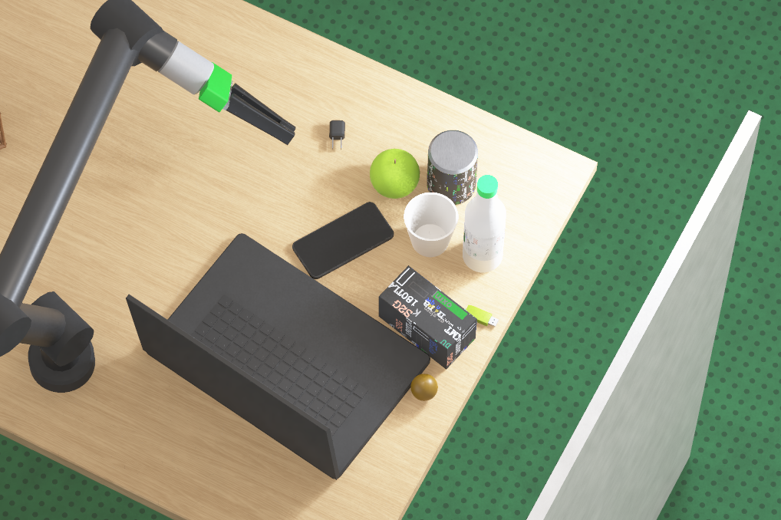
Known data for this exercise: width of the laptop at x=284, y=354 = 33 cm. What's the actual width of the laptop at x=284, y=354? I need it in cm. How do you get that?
Real span ≈ 33.0 cm (given)
No estimate is needed, so the answer is 33.0 cm.
